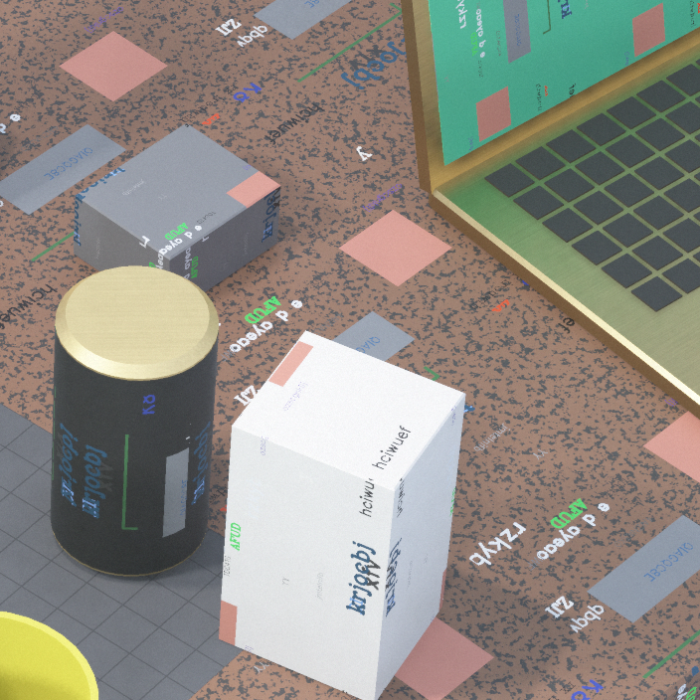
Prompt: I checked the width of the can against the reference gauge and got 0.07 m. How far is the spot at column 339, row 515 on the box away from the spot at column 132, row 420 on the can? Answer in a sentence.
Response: It comes to 0.11 m.

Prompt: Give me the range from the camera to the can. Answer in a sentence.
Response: It's 2 m away.

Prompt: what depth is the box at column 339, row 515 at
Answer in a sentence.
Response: That's 1.96 m.

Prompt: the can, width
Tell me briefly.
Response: 0.07 m wide.

